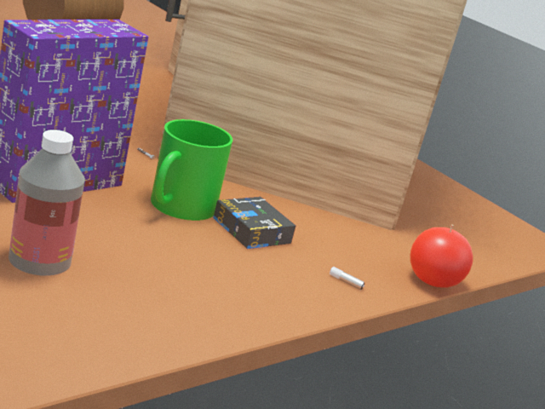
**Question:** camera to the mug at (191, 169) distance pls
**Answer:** 117.1 cm

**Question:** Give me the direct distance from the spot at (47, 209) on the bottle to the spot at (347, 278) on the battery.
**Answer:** 37.3 cm

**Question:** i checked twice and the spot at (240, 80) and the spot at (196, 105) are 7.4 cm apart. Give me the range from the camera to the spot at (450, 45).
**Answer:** 120.7 cm

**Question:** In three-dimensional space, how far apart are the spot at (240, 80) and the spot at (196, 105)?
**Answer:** 7.4 cm

